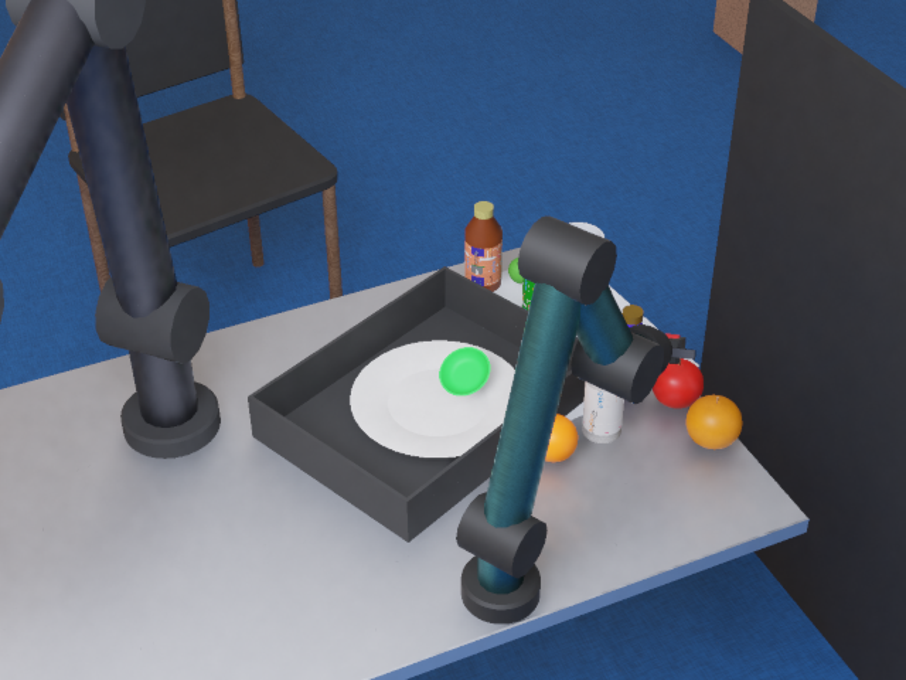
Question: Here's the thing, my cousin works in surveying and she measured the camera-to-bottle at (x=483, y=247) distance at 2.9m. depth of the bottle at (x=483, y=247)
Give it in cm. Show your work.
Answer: Depth ~ 290.0 cm (from the question)
There's nothing to calculate: the depth is 290.0 cm.
